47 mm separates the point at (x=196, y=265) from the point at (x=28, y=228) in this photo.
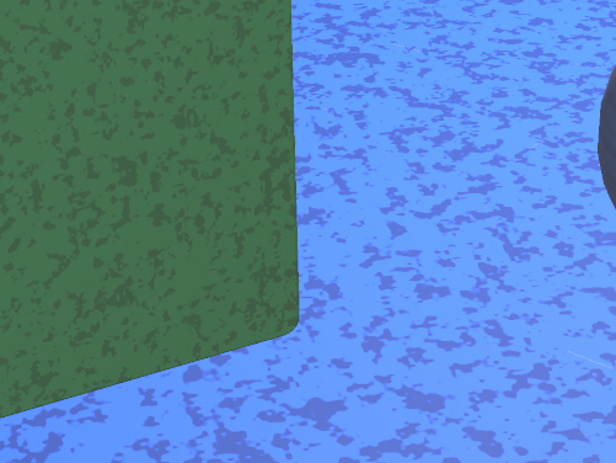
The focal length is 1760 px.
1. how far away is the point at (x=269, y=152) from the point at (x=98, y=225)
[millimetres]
46
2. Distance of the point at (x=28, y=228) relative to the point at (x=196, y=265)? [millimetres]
47
